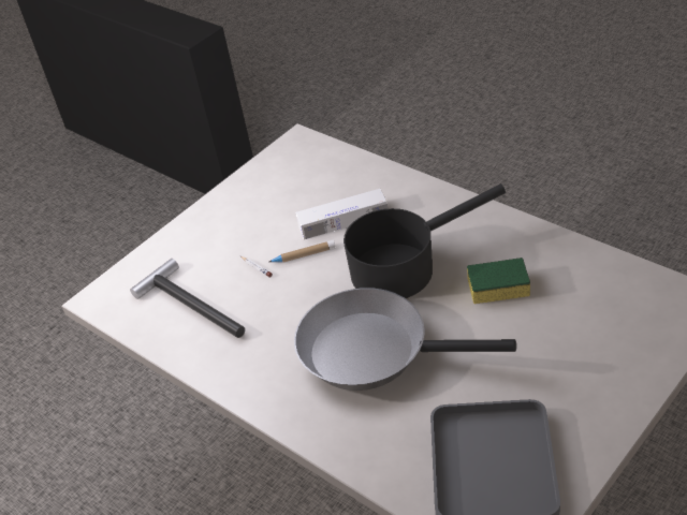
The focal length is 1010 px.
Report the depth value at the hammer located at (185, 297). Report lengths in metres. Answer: 2 m
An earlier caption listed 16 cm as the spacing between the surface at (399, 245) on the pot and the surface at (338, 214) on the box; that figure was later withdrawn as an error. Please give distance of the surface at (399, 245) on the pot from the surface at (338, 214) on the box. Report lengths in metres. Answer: 0.15 m
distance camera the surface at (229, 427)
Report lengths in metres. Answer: 2.62 m
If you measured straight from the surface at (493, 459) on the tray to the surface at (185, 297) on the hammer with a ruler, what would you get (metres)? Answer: 0.71 m
